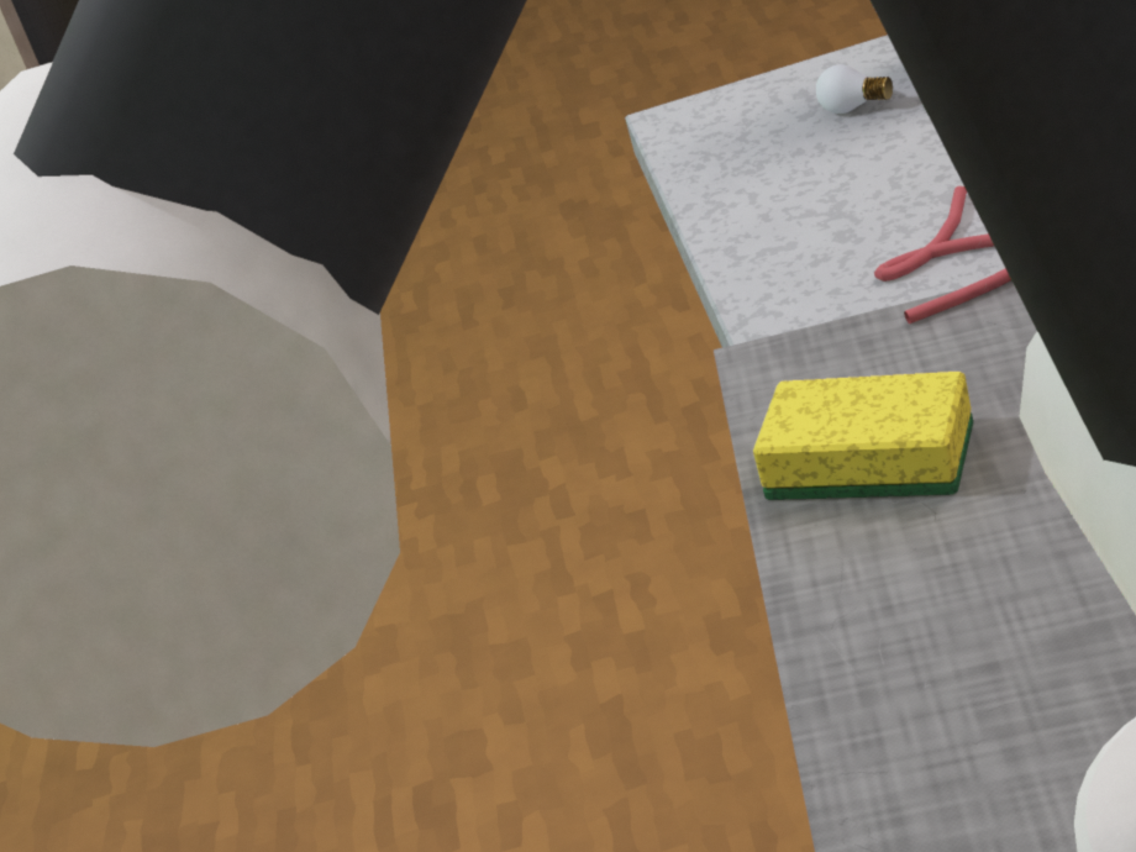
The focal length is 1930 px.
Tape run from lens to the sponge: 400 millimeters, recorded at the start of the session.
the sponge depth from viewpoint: 400 millimeters
